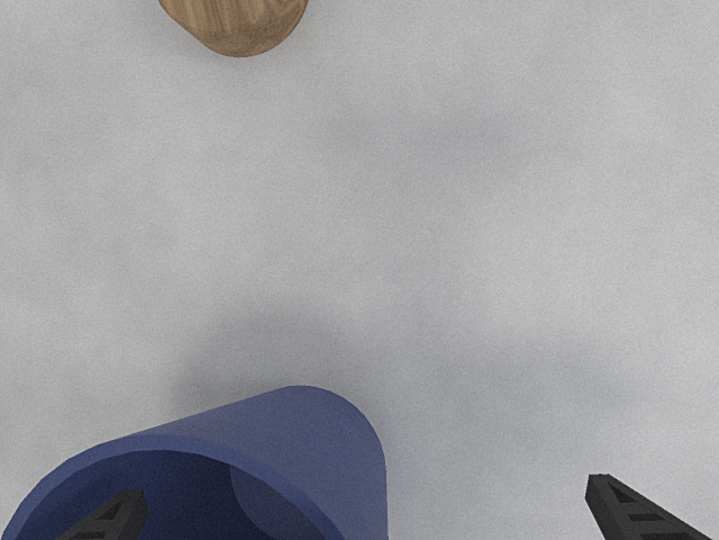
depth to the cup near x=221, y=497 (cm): 18
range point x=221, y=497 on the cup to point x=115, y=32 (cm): 17
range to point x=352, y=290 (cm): 18
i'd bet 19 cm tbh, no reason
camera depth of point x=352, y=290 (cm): 18
